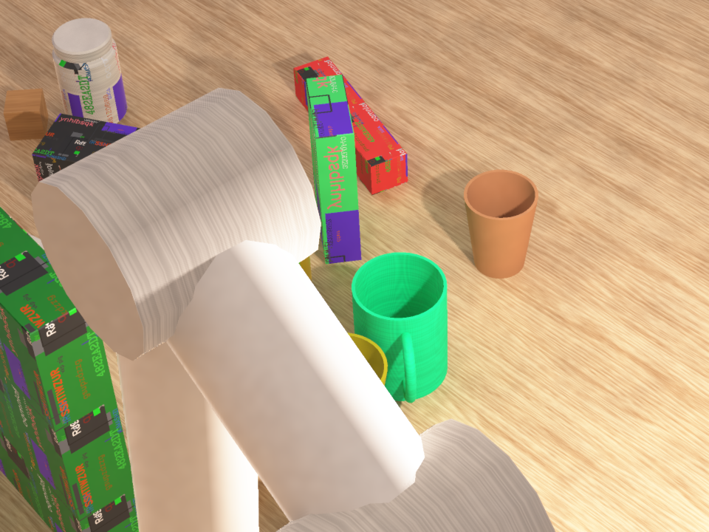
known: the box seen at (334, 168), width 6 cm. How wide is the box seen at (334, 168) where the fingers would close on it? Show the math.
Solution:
True size ≈ 6.0 cm (from the question)
No estimate is needed, so the answer is 6.0 cm.
